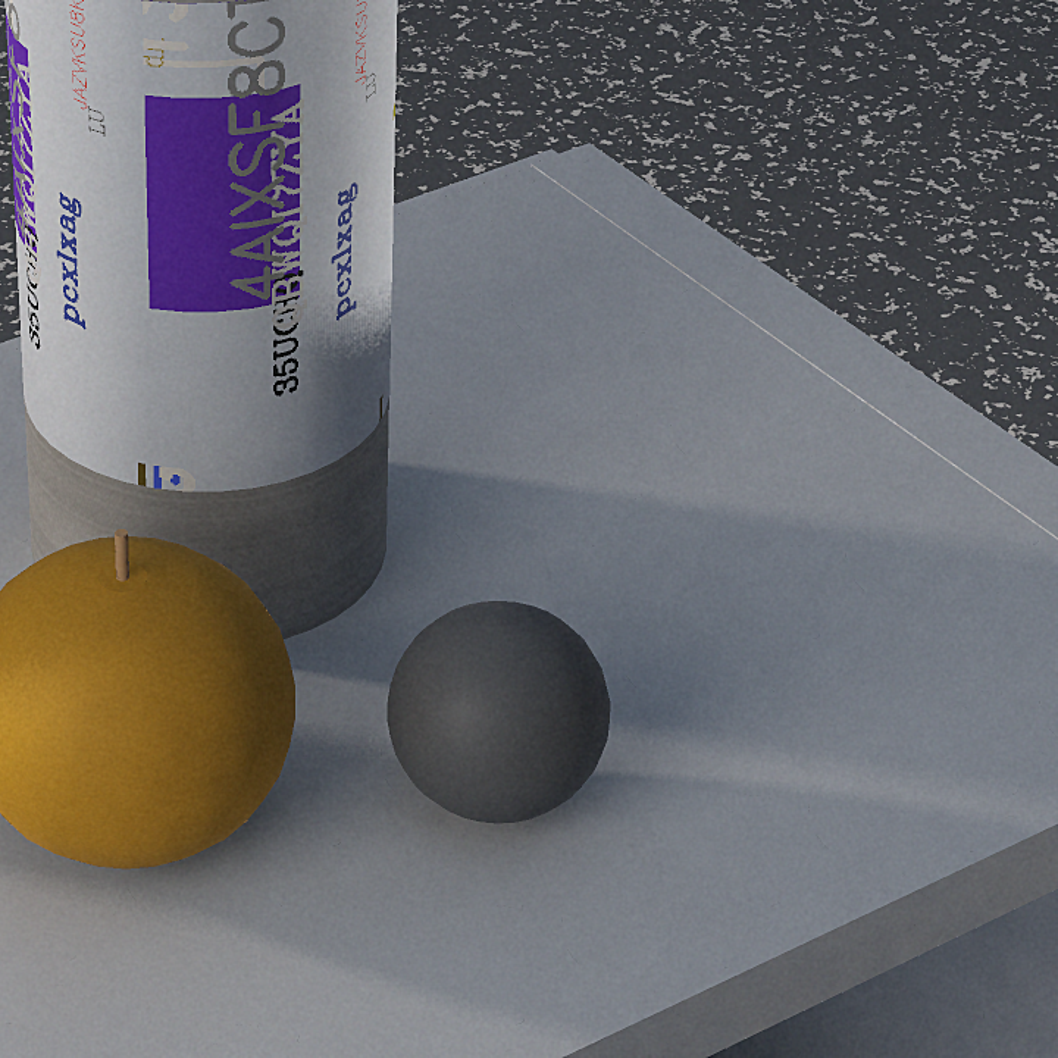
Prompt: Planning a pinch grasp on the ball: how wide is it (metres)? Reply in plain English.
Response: Just about 0.04 metres.

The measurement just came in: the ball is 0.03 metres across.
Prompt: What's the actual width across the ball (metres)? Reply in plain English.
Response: 0.03 metres wide.

